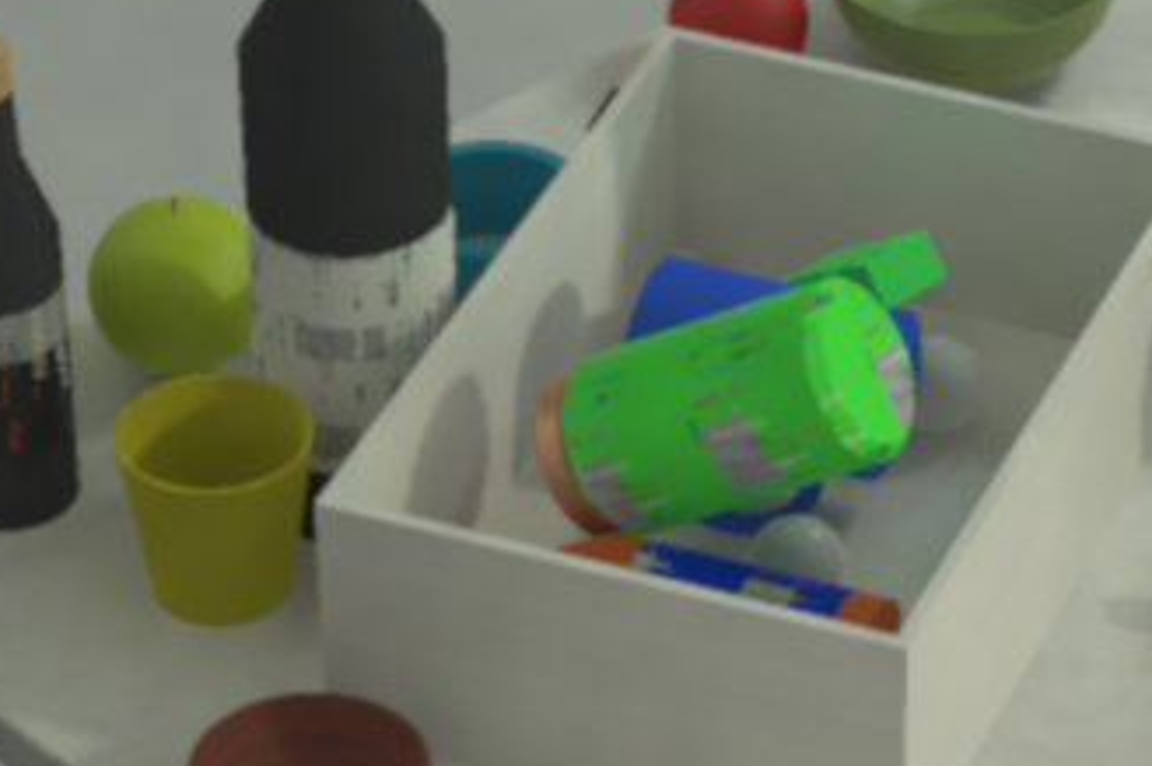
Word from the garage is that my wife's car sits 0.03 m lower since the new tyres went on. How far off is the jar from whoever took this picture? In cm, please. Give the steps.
Physical span ≈ 7.7 cm
Edges: (695, 324), (753, 501)
Span in the image = √((753 - 695)² + (501 - 324)²) = 186 px
Focal length ≈ 7040 px
Distance = focal length × physical span / span in the image = 7040 × 7.7 / 186 = 291.4 cm
